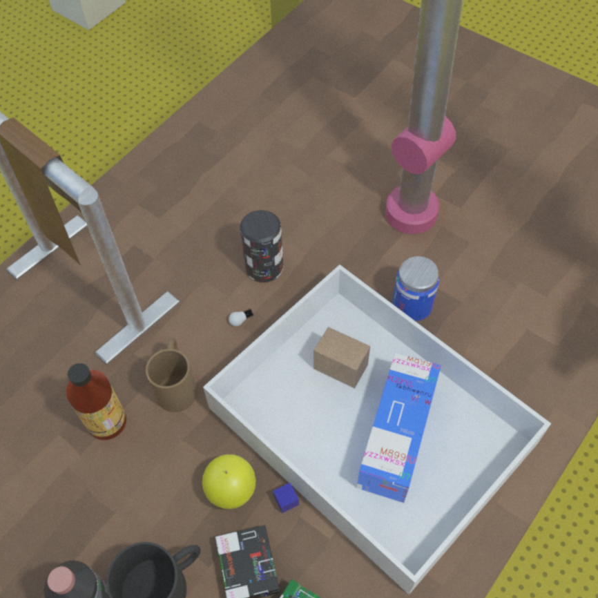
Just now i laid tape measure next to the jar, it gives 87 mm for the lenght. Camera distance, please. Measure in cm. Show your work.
True size = 8.7 cm (given)
Opposite edges: (408, 315), (423, 257)
Size in pixels = sqrt((423 - 408)**2 + (315 - 257)**2) = 60 px
Focal length ~ 760 px
Distance from the camera = focal length * true size / size in pixels = 760 * 8.7 / 60 = 110.2 cm
